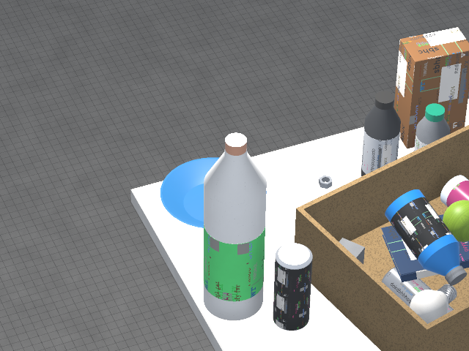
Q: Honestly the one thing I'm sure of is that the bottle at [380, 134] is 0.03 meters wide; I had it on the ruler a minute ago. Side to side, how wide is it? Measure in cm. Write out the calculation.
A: Real span ~ 3.0 cm (from the question)
Answer: 3.0 cm
